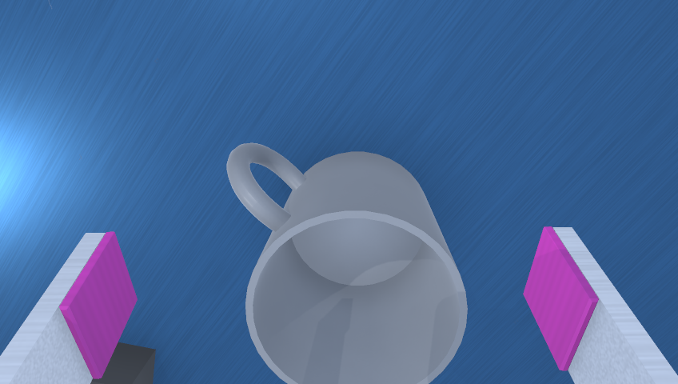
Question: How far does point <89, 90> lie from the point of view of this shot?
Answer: 268 mm

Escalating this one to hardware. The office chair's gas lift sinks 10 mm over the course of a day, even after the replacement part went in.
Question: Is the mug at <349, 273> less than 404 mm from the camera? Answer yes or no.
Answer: yes

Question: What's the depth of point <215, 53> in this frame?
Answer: 259 mm

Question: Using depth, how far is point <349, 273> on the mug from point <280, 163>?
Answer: 88 mm

